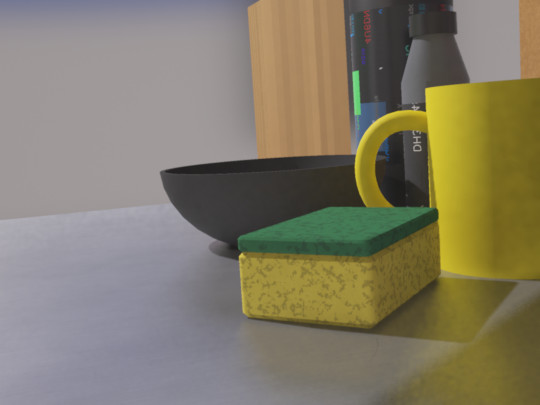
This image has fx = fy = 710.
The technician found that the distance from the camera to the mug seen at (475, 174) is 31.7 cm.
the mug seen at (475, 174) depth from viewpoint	31.7 cm.
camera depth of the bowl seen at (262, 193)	38.8 cm.
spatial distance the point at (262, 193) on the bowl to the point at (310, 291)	13.2 cm.
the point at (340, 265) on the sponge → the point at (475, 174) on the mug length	9.7 cm.
